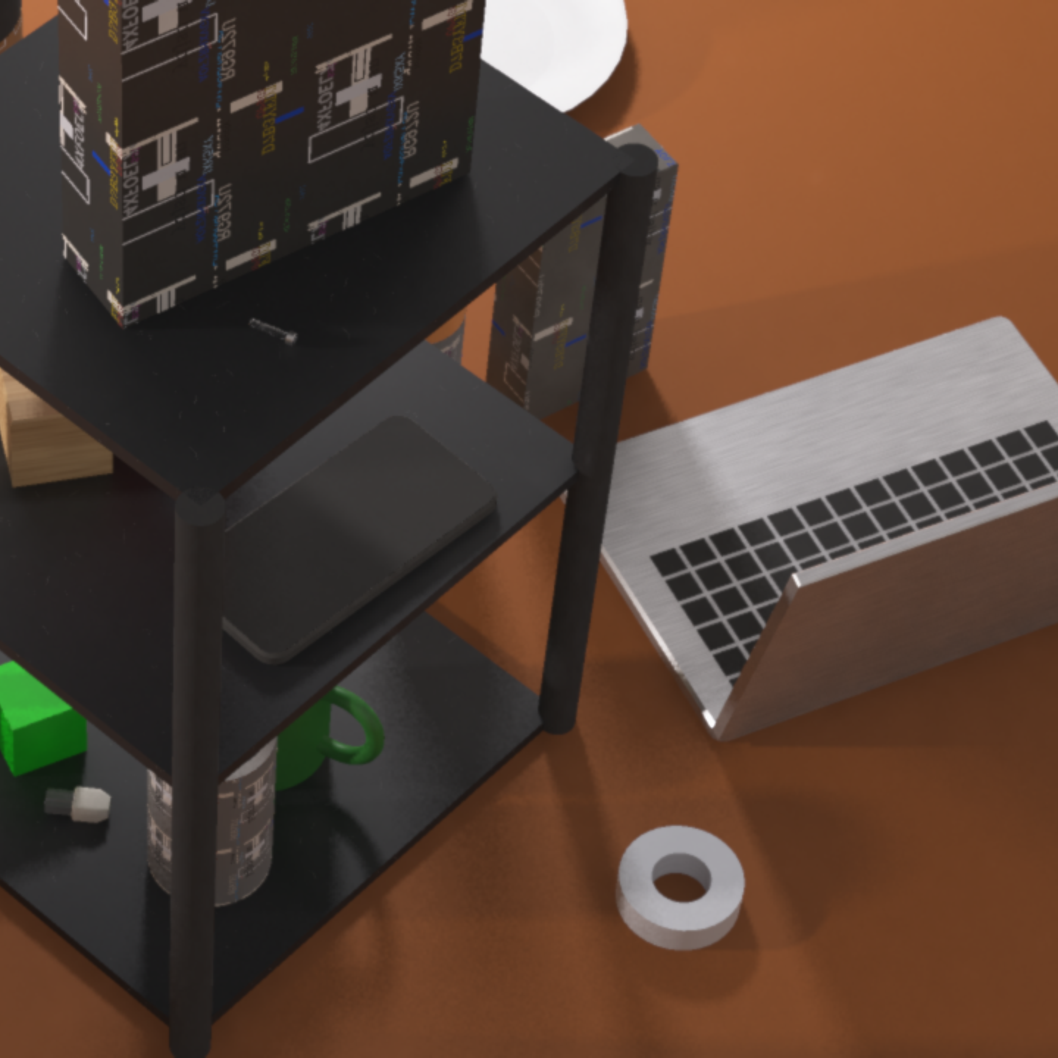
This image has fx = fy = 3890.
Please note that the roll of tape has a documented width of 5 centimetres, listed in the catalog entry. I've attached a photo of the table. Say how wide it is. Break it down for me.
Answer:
Physical size ≈ 5.0 cm (from the question)
No estimate is needed, so the answer is 5.0 cm.
